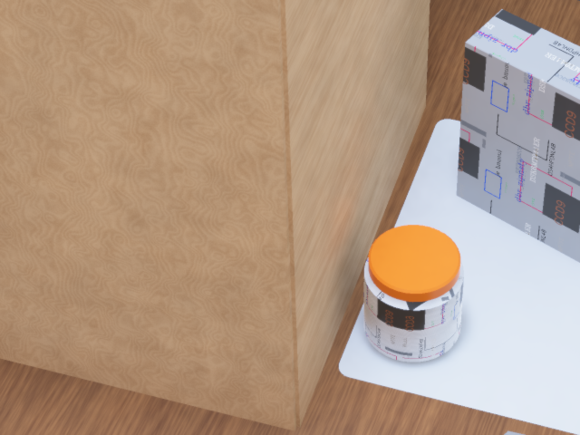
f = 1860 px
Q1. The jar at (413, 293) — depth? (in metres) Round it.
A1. 1.6 meters

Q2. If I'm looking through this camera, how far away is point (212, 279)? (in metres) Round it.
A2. 1.5 meters

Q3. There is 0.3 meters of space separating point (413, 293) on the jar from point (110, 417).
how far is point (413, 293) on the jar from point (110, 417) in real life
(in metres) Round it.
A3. 0.3 meters

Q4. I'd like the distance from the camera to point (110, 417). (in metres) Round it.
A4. 1.7 meters

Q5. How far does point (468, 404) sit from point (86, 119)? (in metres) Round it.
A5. 0.5 meters

